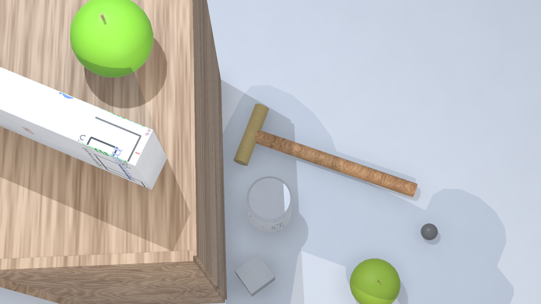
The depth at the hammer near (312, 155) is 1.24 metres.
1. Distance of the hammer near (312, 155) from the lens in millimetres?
1240 mm
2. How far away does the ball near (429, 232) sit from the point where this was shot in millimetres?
1199 mm
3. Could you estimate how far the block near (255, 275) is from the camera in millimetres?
1159 mm
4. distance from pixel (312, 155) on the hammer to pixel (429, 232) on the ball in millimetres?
236 mm
